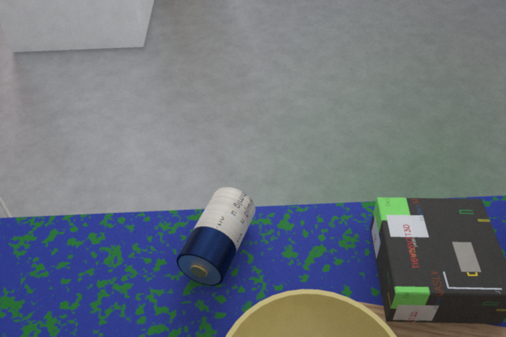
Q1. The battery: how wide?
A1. Close to 0.031 meters.

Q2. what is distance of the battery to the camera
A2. About 0.313 meters from the camera.

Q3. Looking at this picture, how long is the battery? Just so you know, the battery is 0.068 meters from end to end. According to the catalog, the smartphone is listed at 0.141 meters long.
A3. It's 0.068 meters long.

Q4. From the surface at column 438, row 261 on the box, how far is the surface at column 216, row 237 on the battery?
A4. Straight line: 0.137 meters.

